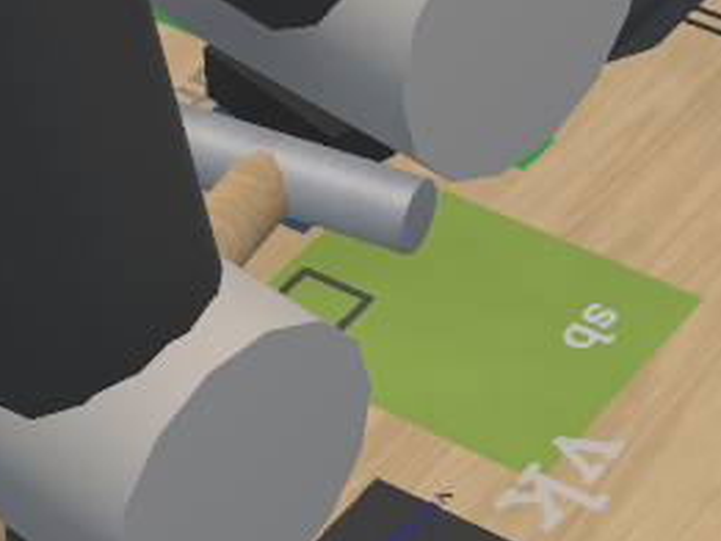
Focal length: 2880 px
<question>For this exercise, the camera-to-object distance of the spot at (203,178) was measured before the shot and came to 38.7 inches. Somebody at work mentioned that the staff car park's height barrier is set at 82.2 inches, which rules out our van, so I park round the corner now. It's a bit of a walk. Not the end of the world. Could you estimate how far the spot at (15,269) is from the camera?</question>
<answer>That's 24.5 inches.</answer>
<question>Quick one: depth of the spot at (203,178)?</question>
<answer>According to the information above, 38.7 inches.</answer>
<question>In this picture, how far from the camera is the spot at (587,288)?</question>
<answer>37.6 inches from the camera.</answer>
